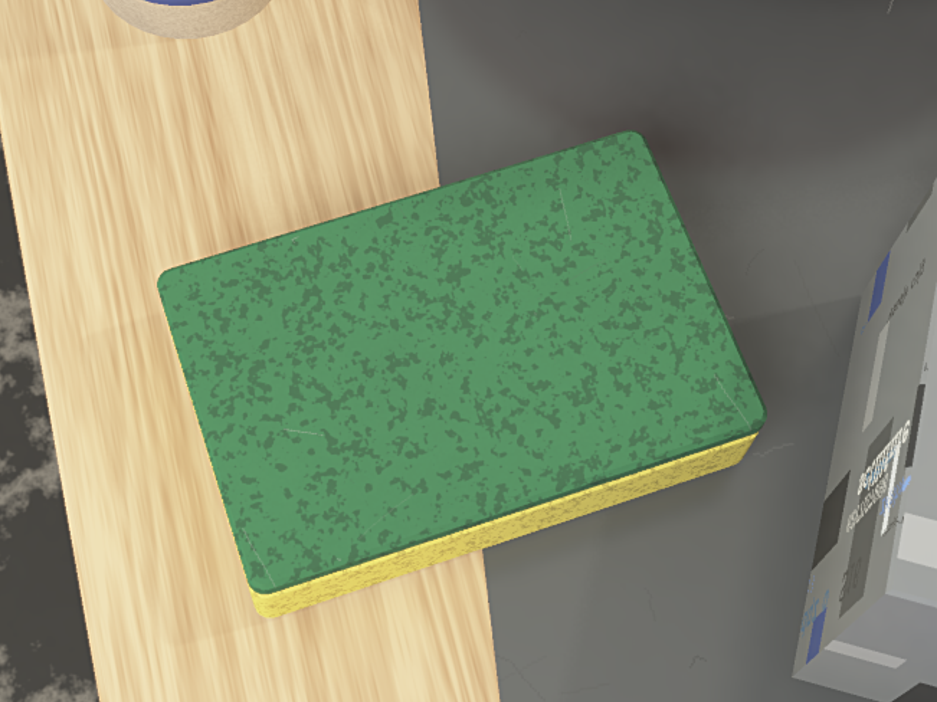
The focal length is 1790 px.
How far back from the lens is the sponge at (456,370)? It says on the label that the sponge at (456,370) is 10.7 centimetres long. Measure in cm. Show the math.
True size ≈ 10.7 cm (your figure)
Edge pixels: (207, 447), (713, 292)
Apparent size = √((713 − 207)² + (447 − 292)²) = 529 px
Distance = focal length × true size ÷ apparent size = 1790 × 10.7 ÷ 529 = 36.2 cm
